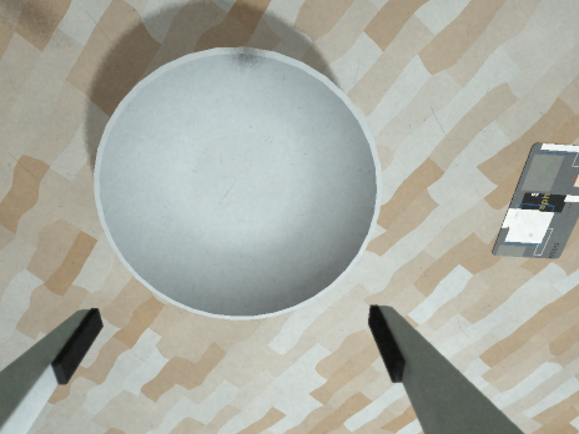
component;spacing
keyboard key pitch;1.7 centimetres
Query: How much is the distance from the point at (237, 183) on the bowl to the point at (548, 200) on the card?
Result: 22.3 centimetres
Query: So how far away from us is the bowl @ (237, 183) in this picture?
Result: 22.8 centimetres
